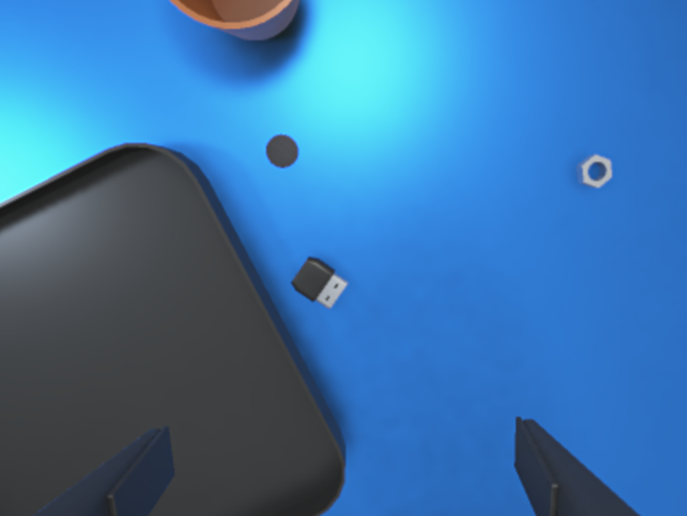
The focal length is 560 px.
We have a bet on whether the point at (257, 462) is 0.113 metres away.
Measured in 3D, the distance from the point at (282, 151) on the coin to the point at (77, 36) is 0.147 metres.
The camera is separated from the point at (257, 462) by 0.411 metres.
